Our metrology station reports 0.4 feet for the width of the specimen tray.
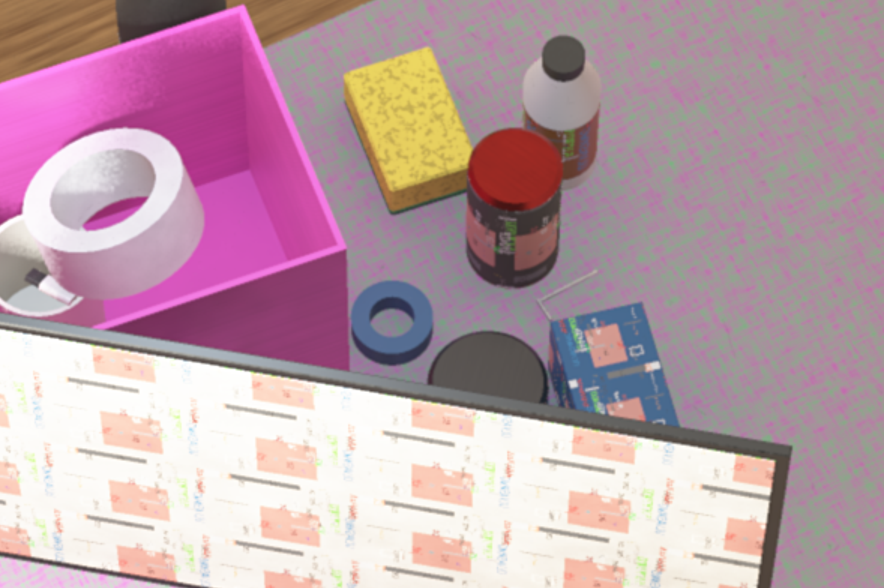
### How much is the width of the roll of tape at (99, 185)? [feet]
~0.4 feet

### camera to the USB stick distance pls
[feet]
~11.3 feet

